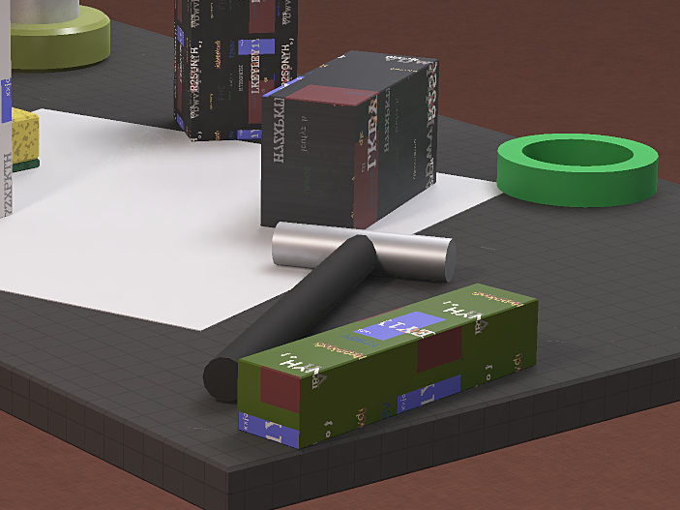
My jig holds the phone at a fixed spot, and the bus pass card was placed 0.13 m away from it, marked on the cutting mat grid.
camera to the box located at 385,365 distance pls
1.6 m

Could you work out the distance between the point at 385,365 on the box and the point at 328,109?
0.4 m

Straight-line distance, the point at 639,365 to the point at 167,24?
5.2 m

